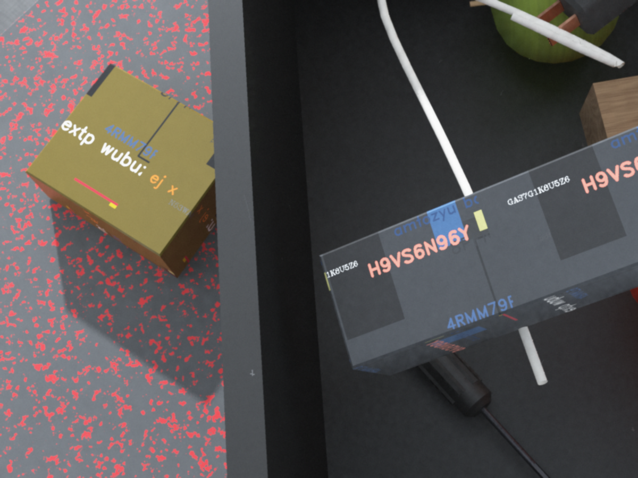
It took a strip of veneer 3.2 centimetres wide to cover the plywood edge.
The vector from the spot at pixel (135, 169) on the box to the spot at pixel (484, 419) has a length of 20.3 centimetres.
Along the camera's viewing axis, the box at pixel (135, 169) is 52.3 centimetres out.
